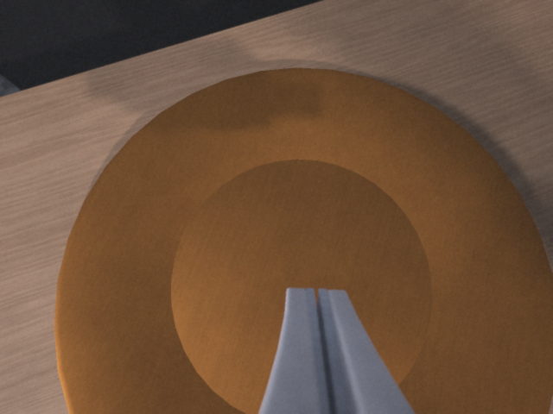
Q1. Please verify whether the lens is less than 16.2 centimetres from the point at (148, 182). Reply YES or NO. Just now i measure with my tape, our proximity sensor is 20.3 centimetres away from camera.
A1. NO

